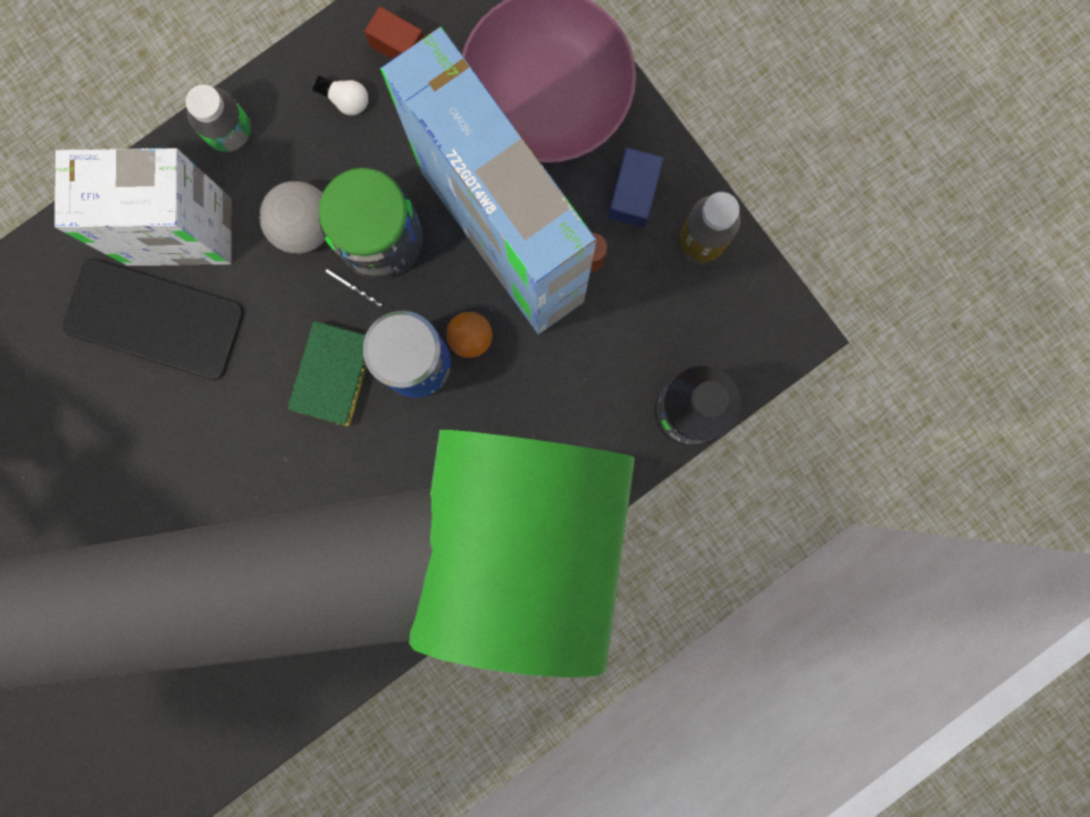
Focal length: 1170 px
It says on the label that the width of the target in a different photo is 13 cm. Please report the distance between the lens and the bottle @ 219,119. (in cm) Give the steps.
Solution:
Real size ~ 4.3 cm
Opposite edges: (200, 134), (237, 104)
Size in the image = sqrt((237 - 200)**2 + (134 - 104)**2) = 48 px
Distance from the camera = focal length * real size / size in the image = 1170 * 4.3 / 48 = 104.8 cm
